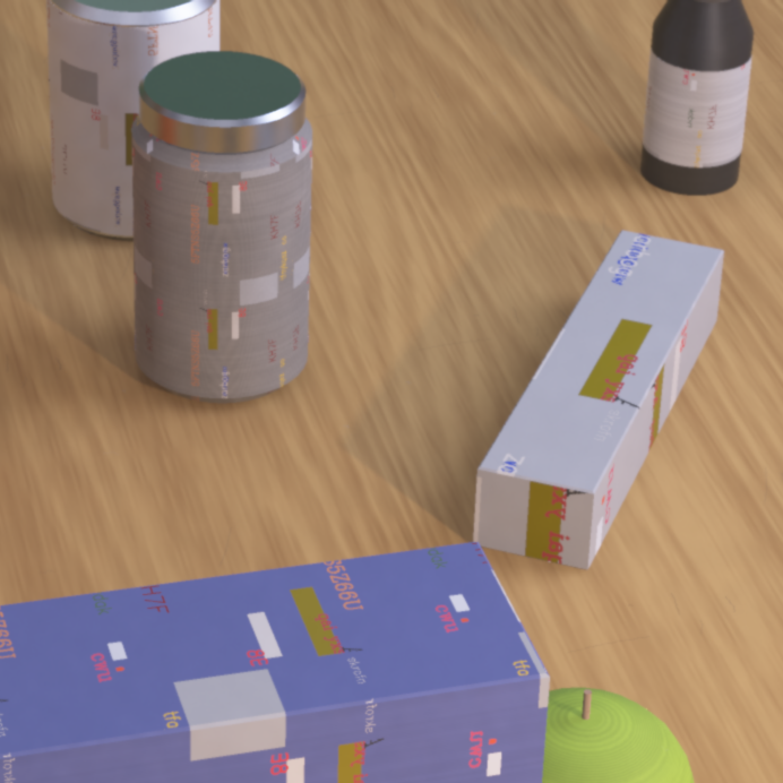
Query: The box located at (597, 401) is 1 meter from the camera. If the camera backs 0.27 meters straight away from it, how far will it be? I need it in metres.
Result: 1.27 meters
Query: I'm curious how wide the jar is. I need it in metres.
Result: about 0.058 meters
